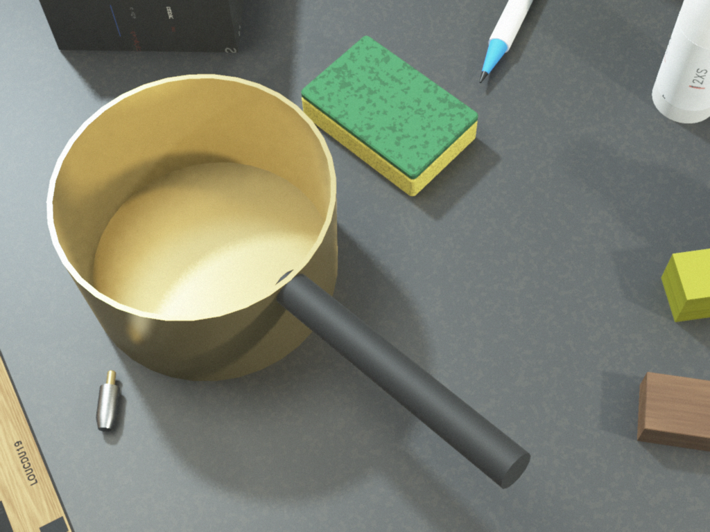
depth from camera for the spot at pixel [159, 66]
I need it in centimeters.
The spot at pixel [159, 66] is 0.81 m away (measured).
81 centimeters
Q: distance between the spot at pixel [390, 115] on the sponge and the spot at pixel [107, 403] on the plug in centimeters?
26.8 centimeters
